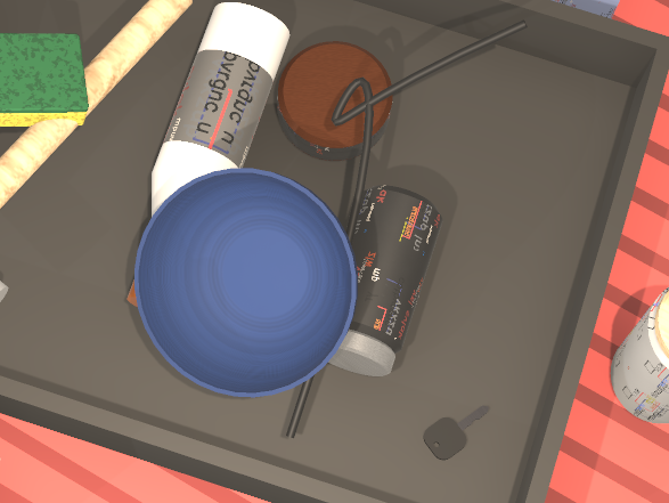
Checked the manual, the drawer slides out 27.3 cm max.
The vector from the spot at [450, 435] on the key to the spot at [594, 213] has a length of 20.2 cm.
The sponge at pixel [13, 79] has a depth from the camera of 122.2 cm.
